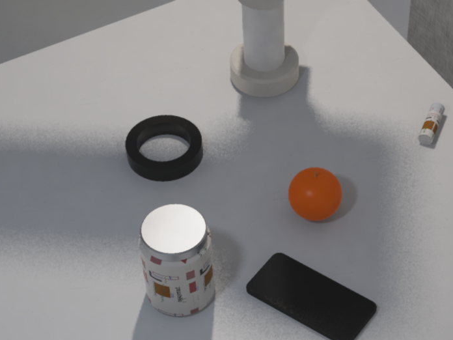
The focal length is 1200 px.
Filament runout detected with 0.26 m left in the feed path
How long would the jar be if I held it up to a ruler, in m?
0.14 m
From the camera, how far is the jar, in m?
1.44 m
